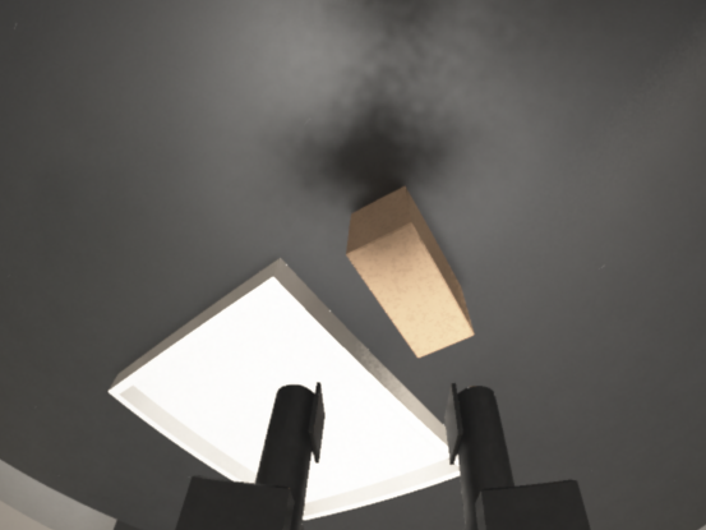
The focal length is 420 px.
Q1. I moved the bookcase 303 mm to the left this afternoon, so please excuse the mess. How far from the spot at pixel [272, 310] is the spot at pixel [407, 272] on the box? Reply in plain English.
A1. Taking depth into account, the spot at pixel [407, 272] on the box and the spot at pixel [272, 310] are 115 mm apart.

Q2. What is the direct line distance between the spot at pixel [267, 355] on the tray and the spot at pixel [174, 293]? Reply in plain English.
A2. As the crow flies, the spot at pixel [267, 355] on the tray to the spot at pixel [174, 293] is 83 mm.

